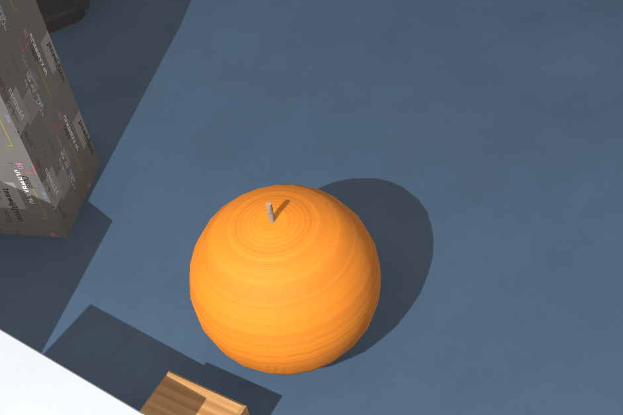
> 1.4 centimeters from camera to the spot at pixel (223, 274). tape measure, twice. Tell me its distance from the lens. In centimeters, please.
It looks closer to 39.1 centimeters, so I'd double-check that 1.4 centimeters.
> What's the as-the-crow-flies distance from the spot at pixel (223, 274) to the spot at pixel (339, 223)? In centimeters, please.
Roughly 5.2 centimeters
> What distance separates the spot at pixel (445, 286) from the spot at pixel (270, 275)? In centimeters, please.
Roughly 10.9 centimeters
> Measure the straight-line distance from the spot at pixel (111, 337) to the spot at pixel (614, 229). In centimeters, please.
Roughly 24.7 centimeters
